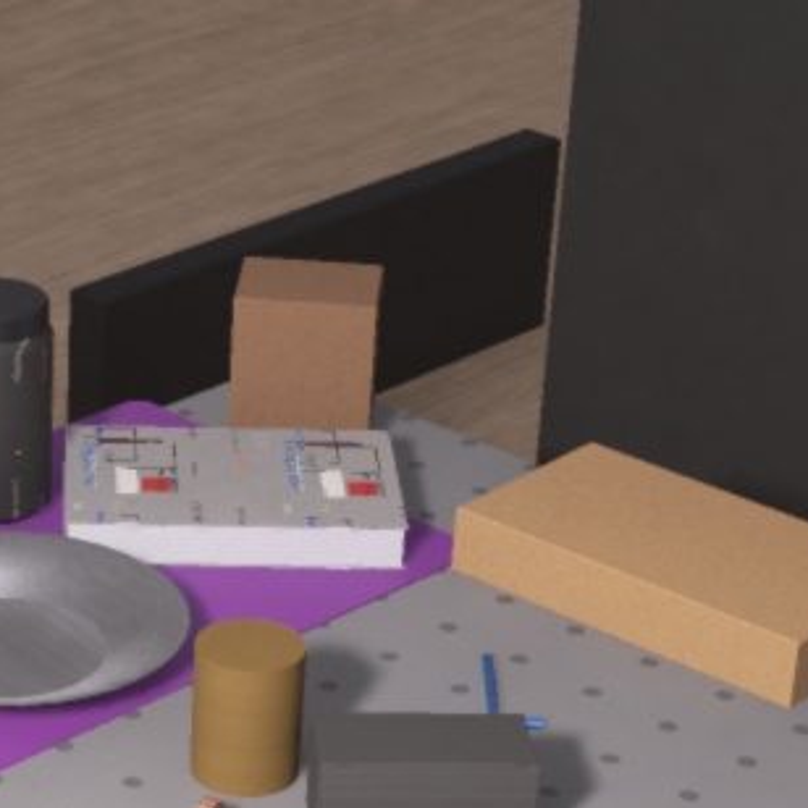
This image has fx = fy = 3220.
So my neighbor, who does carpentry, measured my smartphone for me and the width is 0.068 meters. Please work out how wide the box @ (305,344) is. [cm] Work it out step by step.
Depth ≈ 180.2 cm
Endpoints: (232, 341), (376, 350)
Size in the image = √((376 - 232)² + (350 - 341)²) = 144 px
Actual size = depth · size in the image / focal length = 180.2 · 144 / 3220 = 8.1 cm
